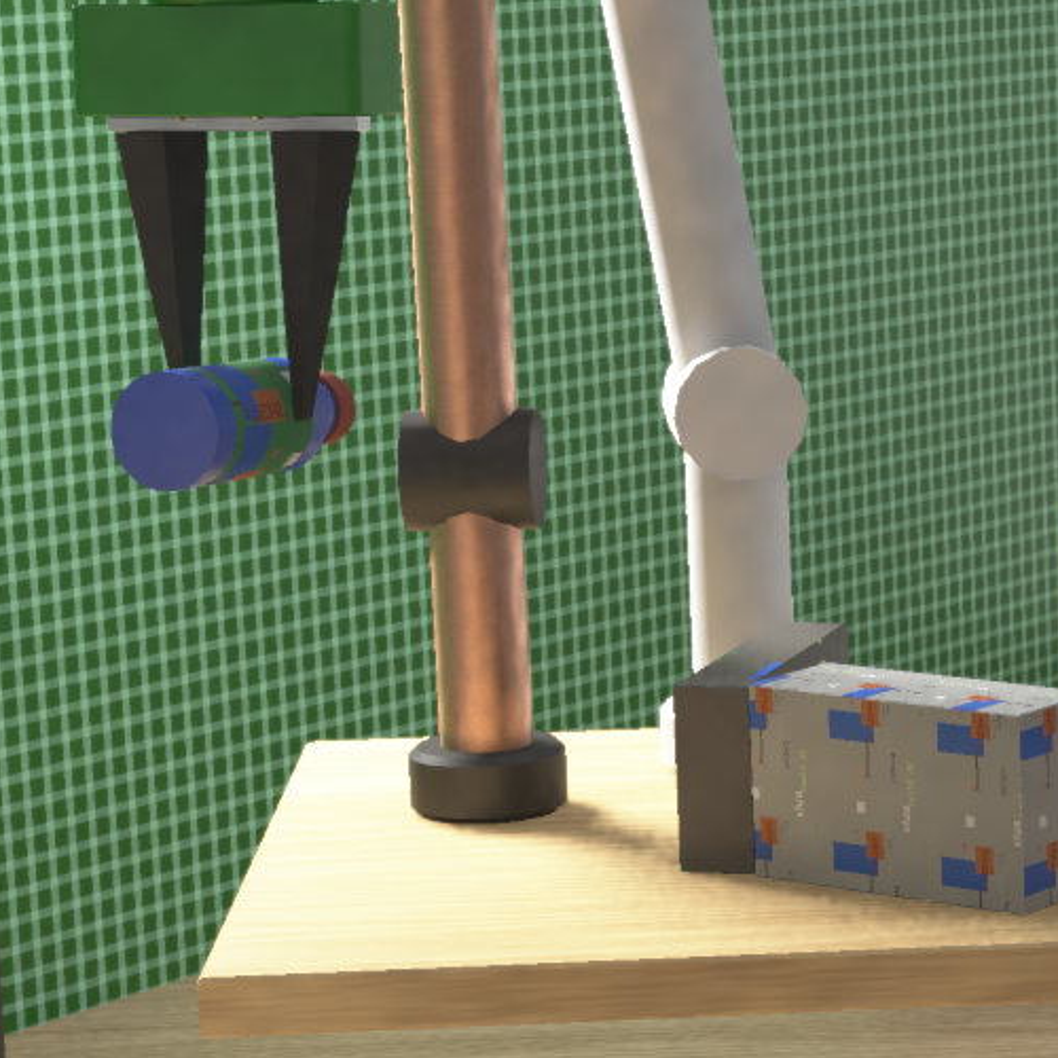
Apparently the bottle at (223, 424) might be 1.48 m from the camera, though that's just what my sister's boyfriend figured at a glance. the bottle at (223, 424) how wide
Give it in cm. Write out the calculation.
Depth: about 177.3 cm
Edge pixels: (223, 365), (243, 480)
Apparent size = sqrt((243 - 223)^2 + (480 - 365)^2) = 117 px
Focal length: about 4590 px
True size = depth * apparent size / focal length = 177.3 * 117 / 4590 = 4.5 cm
